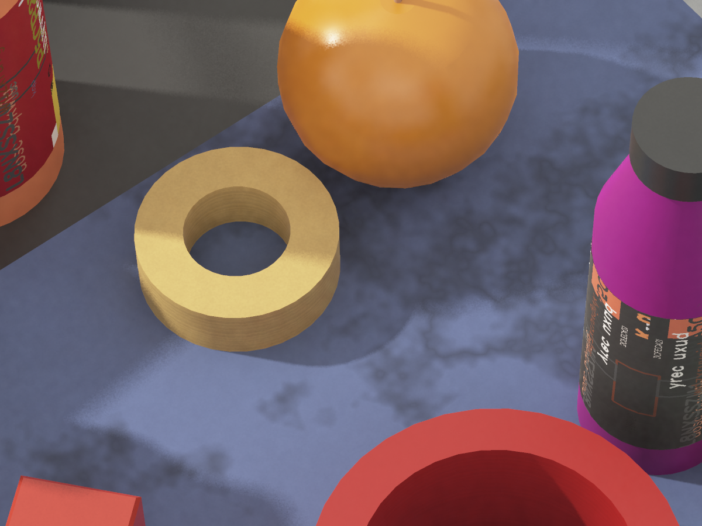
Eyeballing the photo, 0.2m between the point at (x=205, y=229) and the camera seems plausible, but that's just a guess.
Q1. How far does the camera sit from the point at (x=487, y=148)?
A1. 0.95m

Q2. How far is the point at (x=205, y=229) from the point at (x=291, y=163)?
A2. 0.03m

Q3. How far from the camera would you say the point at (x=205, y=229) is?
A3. 0.96m

